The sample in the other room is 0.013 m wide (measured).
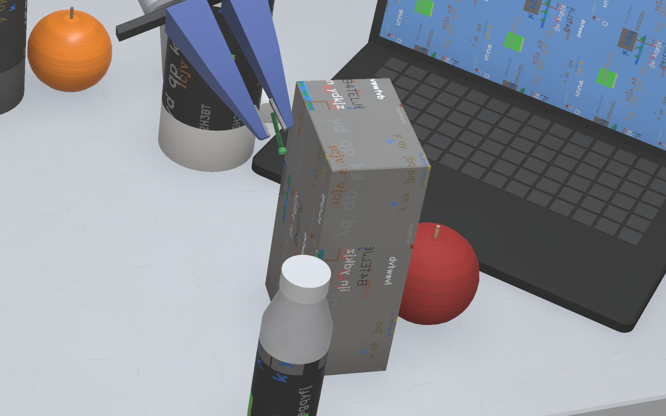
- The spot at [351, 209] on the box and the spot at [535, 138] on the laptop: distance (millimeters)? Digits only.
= 361
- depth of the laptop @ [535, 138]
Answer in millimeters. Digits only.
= 1388
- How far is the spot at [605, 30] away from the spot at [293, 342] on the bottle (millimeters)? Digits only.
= 468
